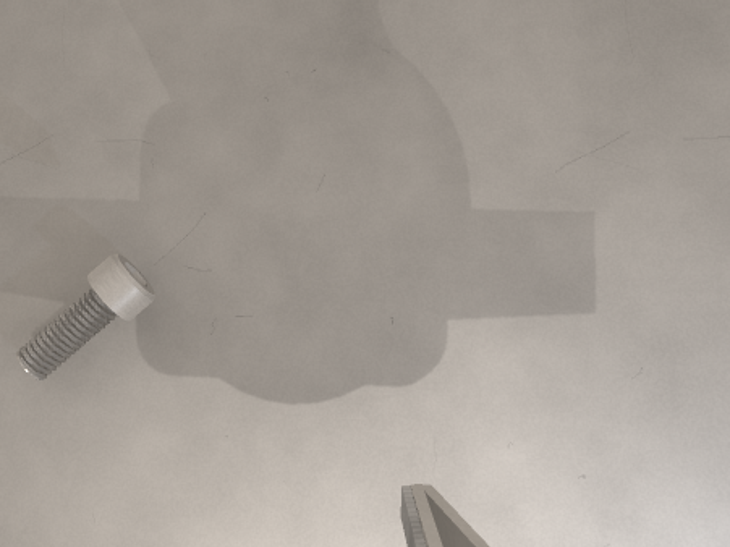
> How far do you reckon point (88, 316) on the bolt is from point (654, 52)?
roughly 18.7 cm
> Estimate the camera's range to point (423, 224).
roughly 22.1 cm
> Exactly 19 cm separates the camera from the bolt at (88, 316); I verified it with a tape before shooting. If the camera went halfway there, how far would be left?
9.5 cm
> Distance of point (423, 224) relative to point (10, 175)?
roughly 12.4 cm
